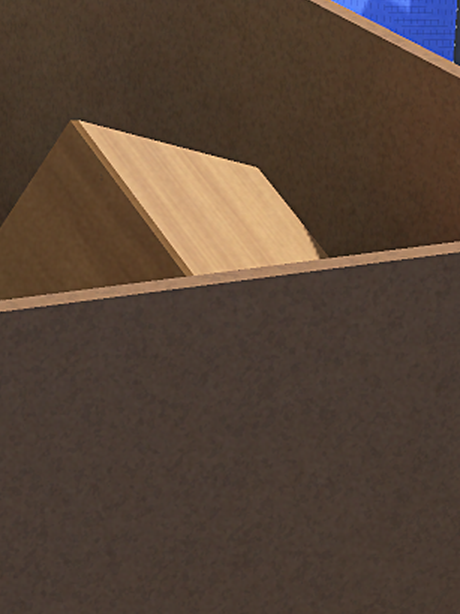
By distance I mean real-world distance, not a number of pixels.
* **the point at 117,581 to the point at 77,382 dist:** 3.4 cm.
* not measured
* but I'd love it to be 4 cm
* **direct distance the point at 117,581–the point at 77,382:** 3.4 cm.
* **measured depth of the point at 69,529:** 41.6 cm.
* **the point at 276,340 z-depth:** 42.2 cm.
